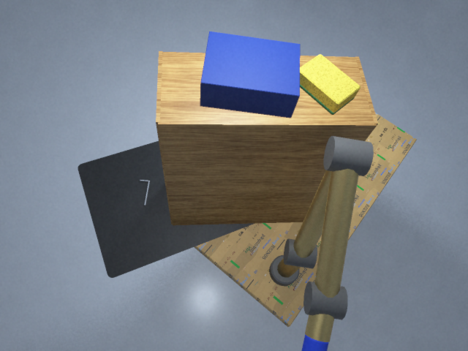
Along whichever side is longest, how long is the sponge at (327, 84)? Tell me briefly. 4 inches end to end.
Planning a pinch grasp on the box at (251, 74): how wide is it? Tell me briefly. Close to 7 inches.
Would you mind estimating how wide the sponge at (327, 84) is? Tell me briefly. The sponge at (327, 84): about 3 inches.
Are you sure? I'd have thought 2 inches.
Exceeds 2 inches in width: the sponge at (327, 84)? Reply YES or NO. YES
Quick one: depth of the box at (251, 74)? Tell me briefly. It's about 25 inches away.
